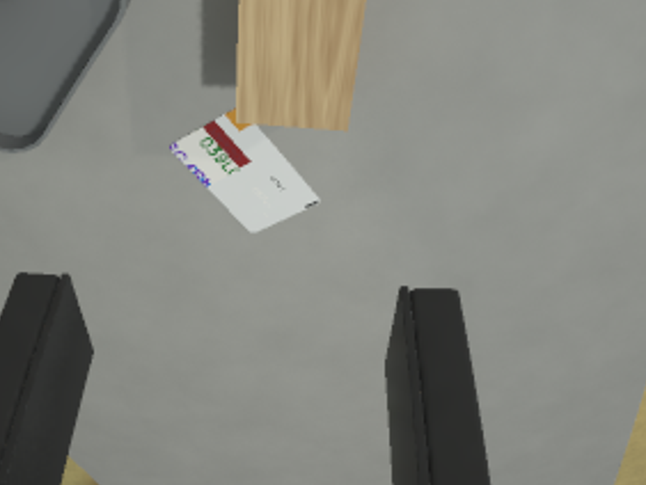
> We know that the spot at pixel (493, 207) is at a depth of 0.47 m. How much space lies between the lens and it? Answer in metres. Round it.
0.47
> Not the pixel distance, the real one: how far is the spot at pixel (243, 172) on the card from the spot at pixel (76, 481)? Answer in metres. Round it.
2.44
